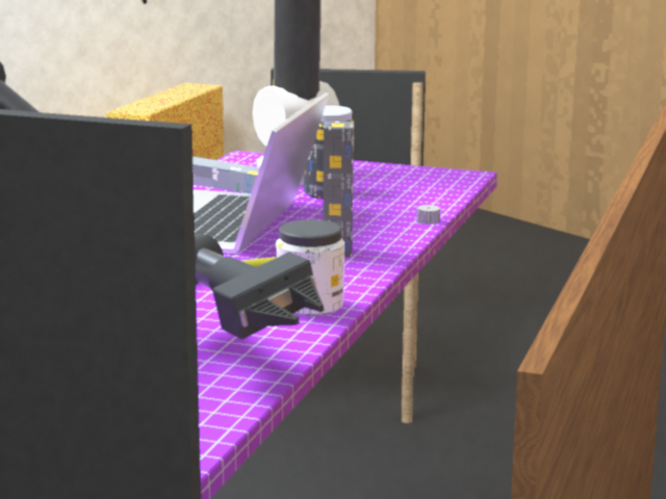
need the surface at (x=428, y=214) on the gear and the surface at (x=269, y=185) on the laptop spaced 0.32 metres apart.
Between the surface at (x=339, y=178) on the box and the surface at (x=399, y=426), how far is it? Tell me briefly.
It comes to 1.64 metres.
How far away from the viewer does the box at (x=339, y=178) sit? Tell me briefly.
It's about 1.89 metres away.
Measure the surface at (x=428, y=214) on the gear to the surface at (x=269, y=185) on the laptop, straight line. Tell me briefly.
I'd say 0.28 metres.
